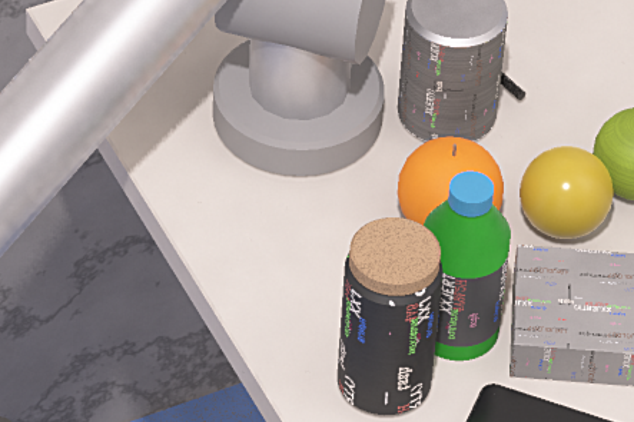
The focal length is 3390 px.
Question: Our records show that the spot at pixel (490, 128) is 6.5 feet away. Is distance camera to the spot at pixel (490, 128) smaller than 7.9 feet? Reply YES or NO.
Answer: YES

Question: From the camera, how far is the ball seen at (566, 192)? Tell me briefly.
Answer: That's 6.2 feet.

